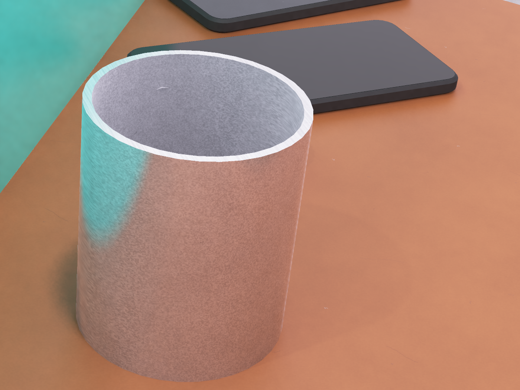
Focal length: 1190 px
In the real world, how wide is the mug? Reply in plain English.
About 7.3 cm.

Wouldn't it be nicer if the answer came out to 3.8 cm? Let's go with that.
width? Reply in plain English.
The mug: about 7.3 cm.

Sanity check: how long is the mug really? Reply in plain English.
Approximately 11.4 cm.

